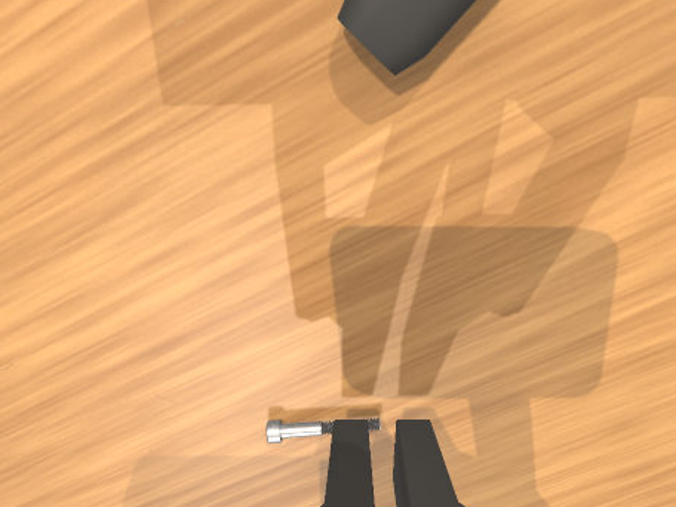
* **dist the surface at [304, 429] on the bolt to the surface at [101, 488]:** 7 cm.
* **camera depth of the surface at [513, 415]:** 16 cm.
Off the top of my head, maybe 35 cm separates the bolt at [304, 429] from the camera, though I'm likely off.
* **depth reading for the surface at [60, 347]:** 14 cm.
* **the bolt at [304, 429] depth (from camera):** 15 cm.
